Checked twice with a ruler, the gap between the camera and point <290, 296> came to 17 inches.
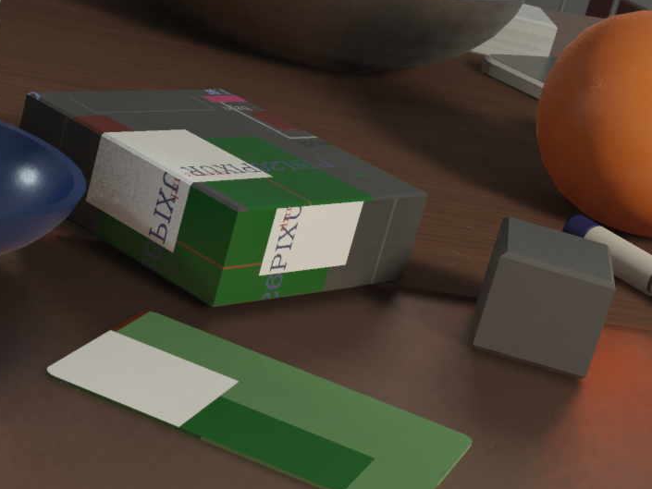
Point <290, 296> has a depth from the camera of 17 inches.
